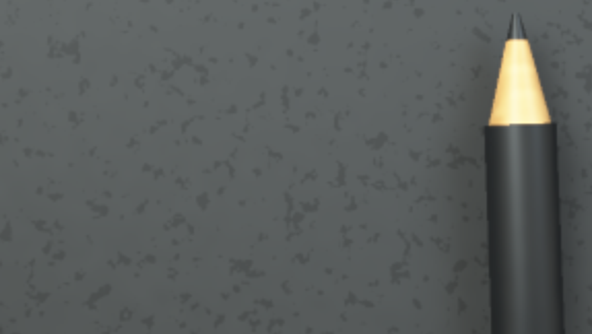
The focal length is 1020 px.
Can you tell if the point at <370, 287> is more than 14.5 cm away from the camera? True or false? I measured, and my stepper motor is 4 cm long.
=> true
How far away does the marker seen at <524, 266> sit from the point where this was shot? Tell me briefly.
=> The camera is 17.8 cm from the marker seen at <524, 266>.
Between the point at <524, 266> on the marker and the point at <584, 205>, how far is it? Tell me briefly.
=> Looks like 2.3 cm.
